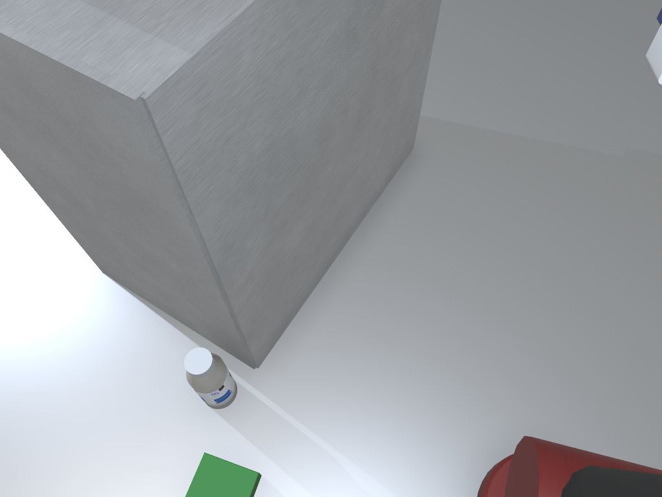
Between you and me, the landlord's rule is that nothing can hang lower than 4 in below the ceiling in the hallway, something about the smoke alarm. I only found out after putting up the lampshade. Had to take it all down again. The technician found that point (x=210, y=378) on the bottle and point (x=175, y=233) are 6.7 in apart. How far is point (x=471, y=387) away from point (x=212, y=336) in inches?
It comes to 10.4 in.
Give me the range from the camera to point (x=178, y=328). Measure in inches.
The camera is 21.9 in from point (x=178, y=328).
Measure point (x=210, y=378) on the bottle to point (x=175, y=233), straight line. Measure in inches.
Using the given value, 6.7 in.
